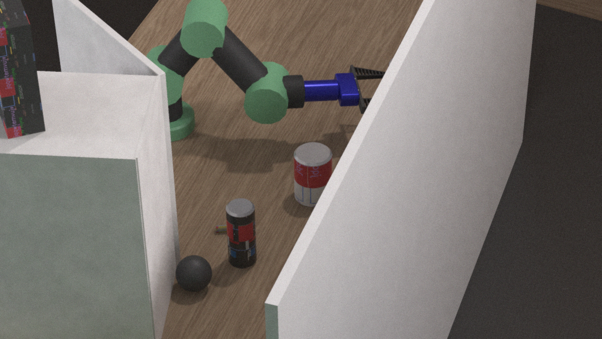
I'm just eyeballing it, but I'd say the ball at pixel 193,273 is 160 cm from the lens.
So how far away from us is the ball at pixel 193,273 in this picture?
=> 278 cm
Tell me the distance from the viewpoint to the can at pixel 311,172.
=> 295 cm
